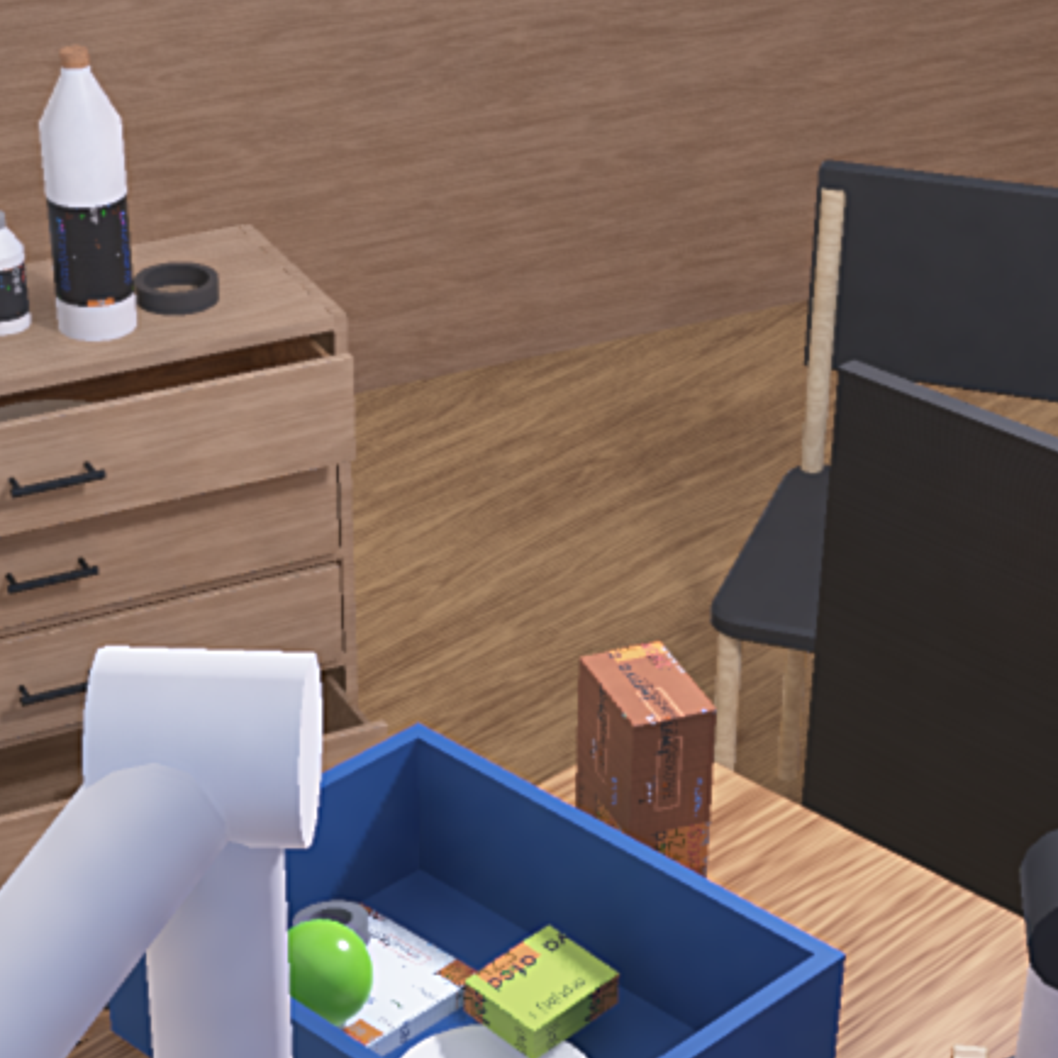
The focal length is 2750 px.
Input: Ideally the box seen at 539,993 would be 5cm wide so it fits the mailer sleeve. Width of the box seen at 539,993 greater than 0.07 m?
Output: Yep
